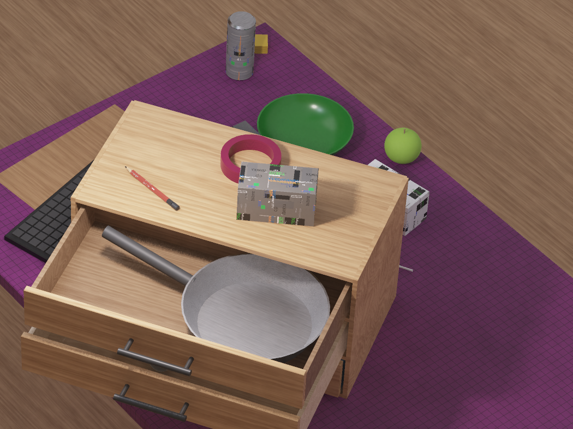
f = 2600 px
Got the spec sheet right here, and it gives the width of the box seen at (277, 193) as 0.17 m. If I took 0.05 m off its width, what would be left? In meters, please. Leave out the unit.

0.12

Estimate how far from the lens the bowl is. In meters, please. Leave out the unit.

6.52

